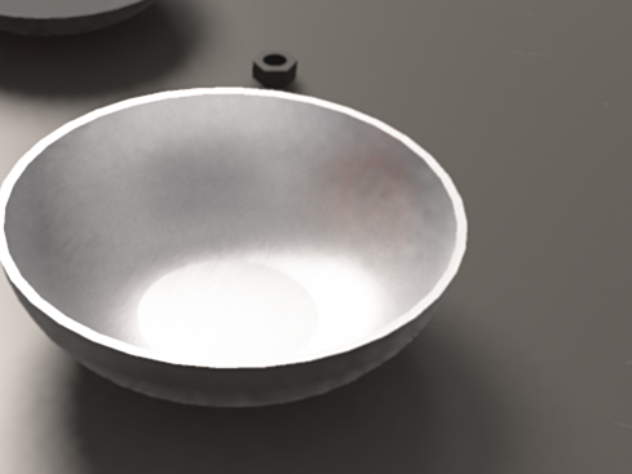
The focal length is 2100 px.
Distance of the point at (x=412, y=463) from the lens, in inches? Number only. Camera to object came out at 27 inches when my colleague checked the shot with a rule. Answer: 27
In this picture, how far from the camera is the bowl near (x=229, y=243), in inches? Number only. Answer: 30.3
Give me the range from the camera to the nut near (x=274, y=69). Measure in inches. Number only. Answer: 33.9
